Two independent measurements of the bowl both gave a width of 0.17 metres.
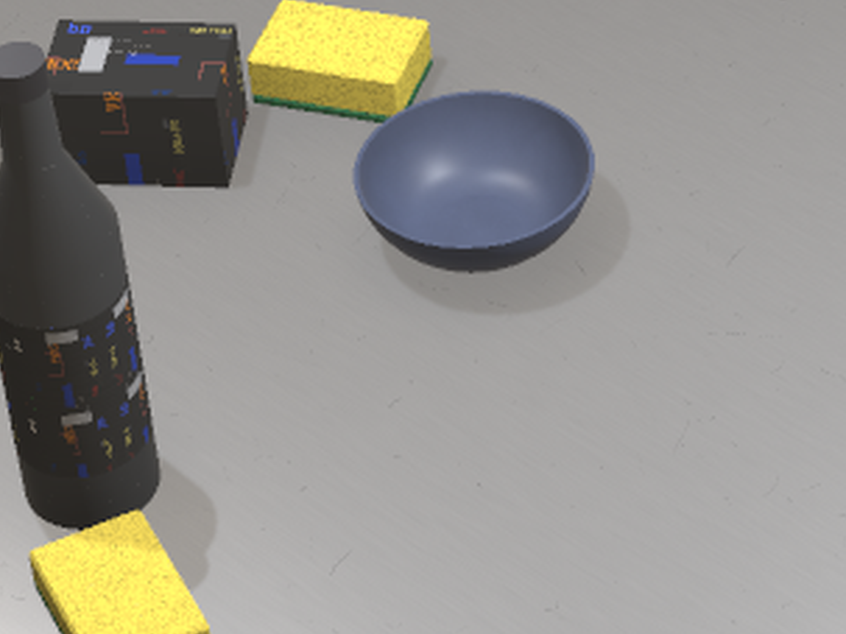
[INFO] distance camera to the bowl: 2.87 metres
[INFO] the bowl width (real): 0.17 metres
